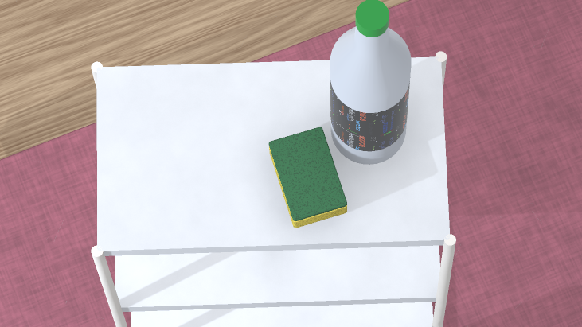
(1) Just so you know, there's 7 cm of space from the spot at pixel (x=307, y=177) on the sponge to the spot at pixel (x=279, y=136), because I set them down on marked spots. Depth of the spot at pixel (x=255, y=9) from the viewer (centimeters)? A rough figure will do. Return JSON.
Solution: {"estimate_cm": 397}
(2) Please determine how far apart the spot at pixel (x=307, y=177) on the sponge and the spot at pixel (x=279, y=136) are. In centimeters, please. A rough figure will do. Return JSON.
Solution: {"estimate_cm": 7}
